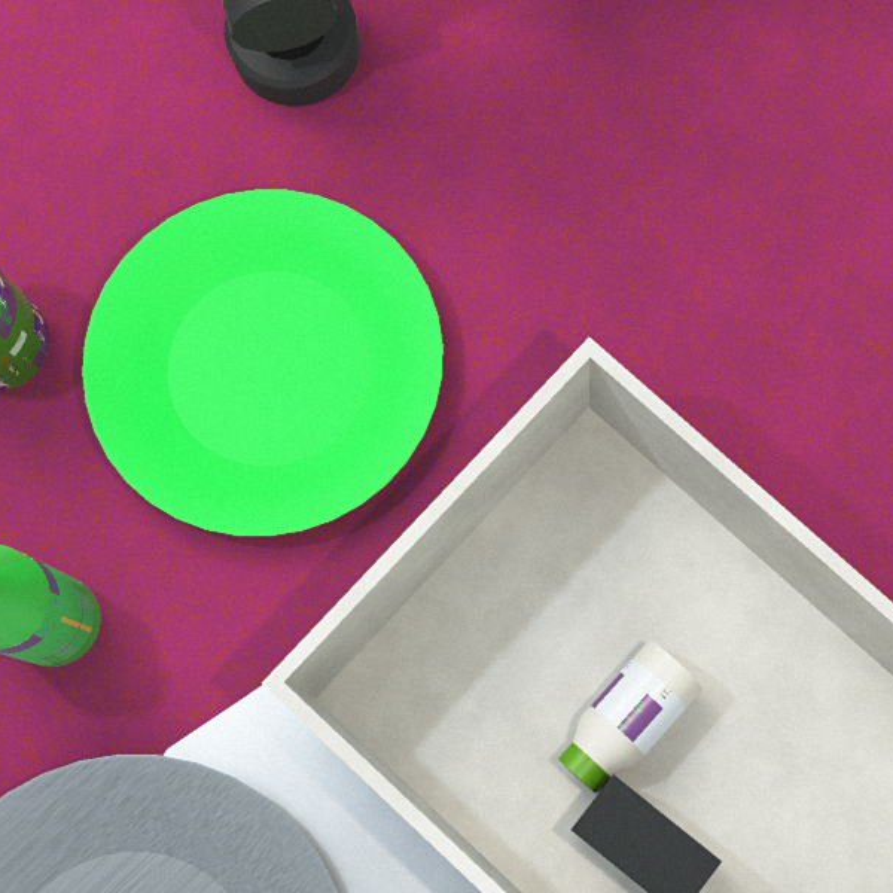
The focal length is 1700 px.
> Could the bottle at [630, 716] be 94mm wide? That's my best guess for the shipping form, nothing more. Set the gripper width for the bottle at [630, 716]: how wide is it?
approximately 41mm
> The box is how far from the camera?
approximately 952mm
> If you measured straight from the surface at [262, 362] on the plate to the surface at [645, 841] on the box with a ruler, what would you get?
approximately 380mm
